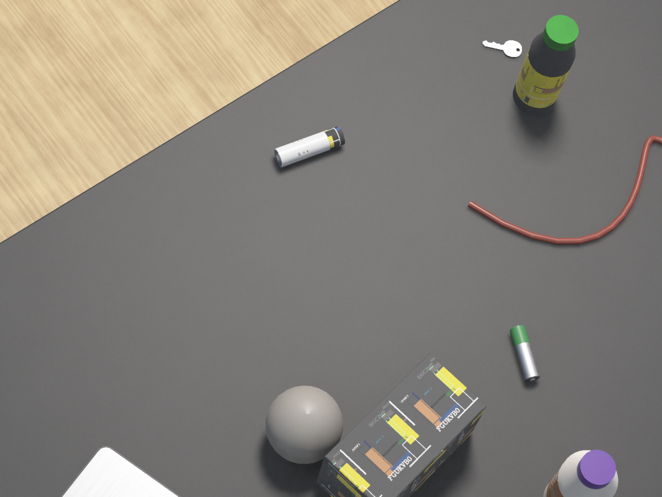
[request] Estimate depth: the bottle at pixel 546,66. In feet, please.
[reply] 5.5 feet
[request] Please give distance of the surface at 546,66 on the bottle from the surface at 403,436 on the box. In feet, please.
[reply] 1.2 feet
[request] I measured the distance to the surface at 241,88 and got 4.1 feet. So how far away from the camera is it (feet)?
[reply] 4.1 feet
